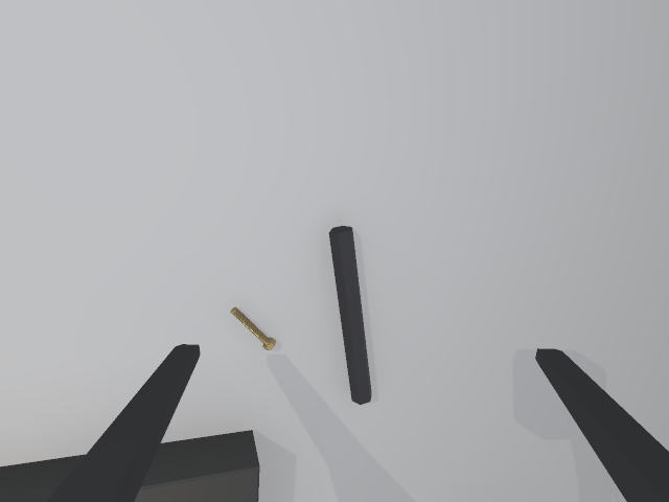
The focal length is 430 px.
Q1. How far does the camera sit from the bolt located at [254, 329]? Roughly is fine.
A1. about 7 inches

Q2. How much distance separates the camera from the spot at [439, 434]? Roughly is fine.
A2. about 9 inches

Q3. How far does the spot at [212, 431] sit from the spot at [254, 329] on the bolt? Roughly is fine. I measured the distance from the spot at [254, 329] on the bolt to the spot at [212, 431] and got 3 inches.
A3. 3 inches

